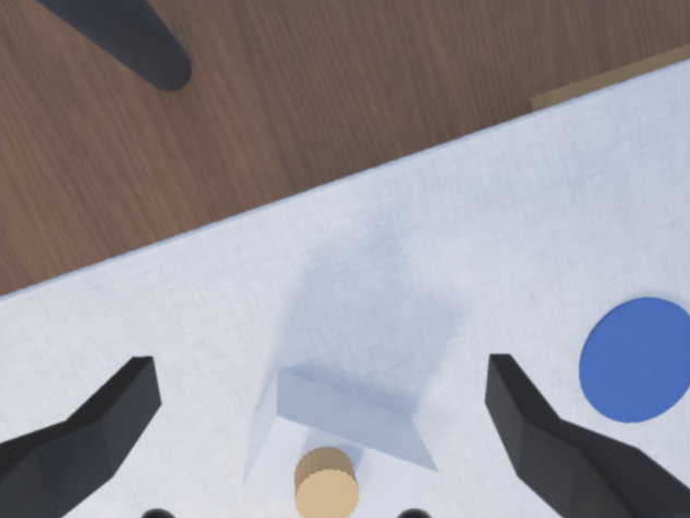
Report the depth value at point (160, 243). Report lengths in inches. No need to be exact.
roughly 11 inches
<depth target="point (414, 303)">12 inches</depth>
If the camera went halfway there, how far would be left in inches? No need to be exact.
6 inches
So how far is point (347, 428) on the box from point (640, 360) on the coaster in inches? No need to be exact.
roughly 9 inches
